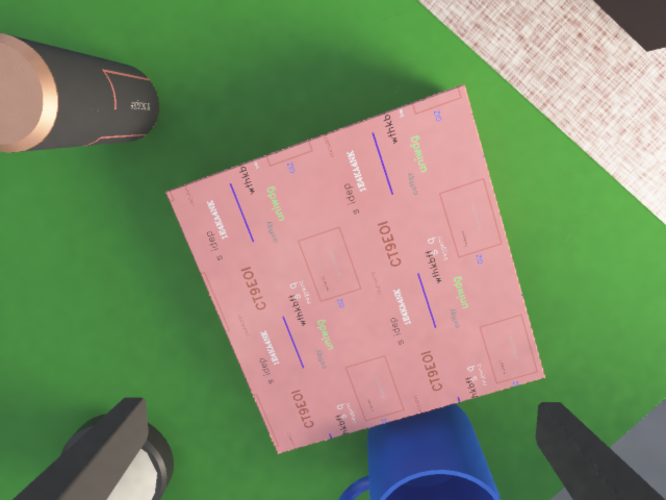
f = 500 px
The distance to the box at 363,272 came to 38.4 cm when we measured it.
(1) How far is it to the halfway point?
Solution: 19.2 cm
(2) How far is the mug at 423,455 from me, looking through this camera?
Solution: approx. 39.6 cm
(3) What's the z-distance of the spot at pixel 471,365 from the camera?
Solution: approx. 40 cm
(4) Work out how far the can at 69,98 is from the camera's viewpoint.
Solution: approx. 28.7 cm
